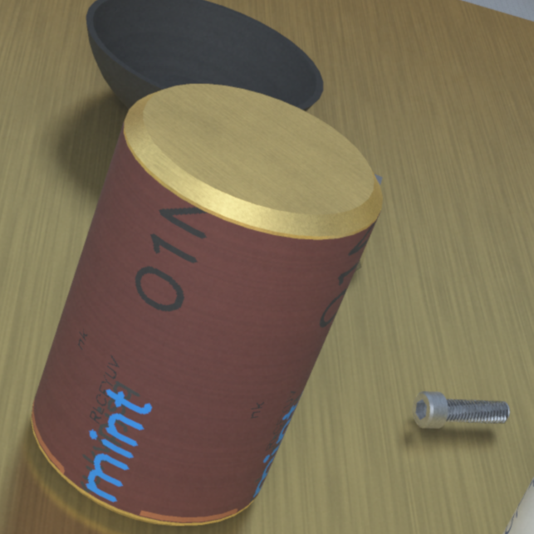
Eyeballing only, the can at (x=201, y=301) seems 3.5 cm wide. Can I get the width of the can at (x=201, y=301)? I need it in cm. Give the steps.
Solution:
Distance ≈ 45.8 cm
Opposite edges: (80, 256), (317, 357)
Apparent size = √((317 − 80)² + (357 − 256)²) = 258 px
Focal length ≈ 1640 px
Physical size = distance × apparent size / focal length = 45.8 × 258 / 1640 = 7.2 cm
